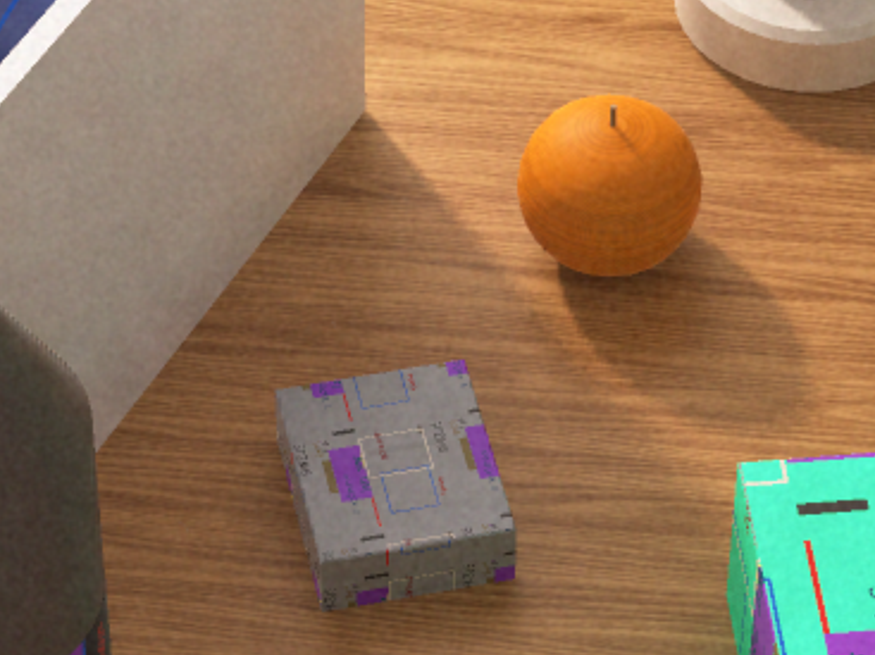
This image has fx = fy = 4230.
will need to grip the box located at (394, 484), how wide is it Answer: 8 cm
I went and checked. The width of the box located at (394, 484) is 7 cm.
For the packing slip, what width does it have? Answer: 7 cm
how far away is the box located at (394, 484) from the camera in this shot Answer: 144 cm
